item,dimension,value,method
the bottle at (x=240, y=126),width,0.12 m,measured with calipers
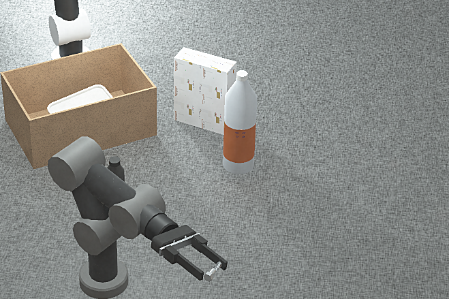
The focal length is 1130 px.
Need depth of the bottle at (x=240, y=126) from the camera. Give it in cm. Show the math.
Real span = 12.0 cm (from the question)
Endpoints: (224, 121), (255, 122)
Span in pixels = √((255 - 224)² + (122 - 121)²) = 31 px
Distance from the camera = focal length × real span / span in pixels = 1130 × 12.0 / 31 = 437.4 cm
